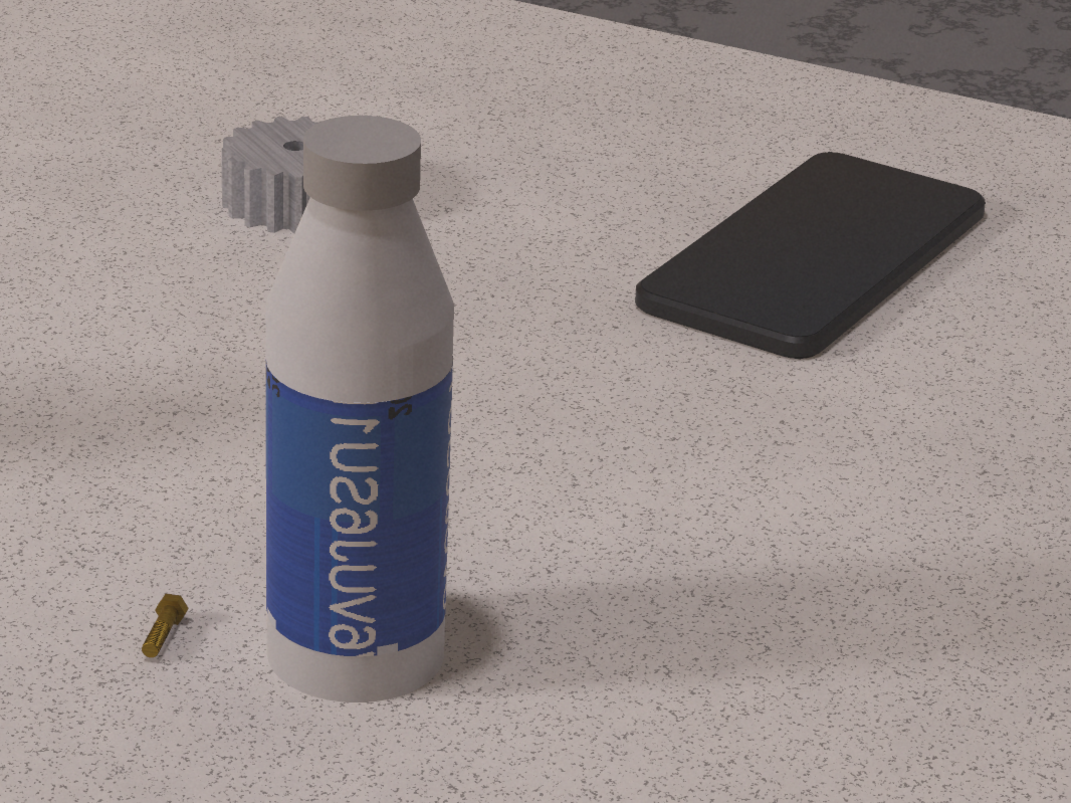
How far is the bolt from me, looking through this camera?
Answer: Its depth is about 86.8cm.
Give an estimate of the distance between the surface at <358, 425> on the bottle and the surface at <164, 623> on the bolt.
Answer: Roughly 10.1cm.
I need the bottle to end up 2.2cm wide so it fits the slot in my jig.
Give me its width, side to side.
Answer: Looks like 4.8cm.
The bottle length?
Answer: Roughly 16.1cm at its longest.
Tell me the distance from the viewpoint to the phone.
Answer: I'd estimate 107.7cm.
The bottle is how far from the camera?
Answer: Looks like 80.5cm.
